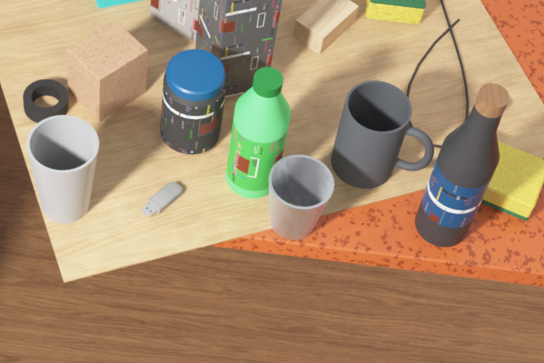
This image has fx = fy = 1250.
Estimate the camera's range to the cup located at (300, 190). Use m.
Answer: 1.37 m.
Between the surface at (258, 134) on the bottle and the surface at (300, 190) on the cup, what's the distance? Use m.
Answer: 0.11 m.
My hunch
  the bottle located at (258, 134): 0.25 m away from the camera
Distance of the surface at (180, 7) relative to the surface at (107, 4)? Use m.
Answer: 0.1 m.
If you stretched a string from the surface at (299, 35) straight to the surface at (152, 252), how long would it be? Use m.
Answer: 0.35 m.
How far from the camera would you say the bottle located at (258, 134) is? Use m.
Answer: 1.29 m.
